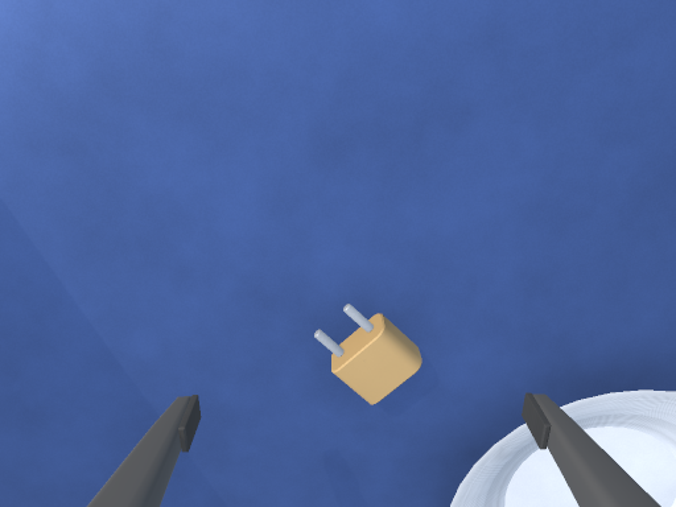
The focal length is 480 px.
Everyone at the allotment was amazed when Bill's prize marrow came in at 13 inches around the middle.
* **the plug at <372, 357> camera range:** 9 inches
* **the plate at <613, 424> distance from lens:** 10 inches
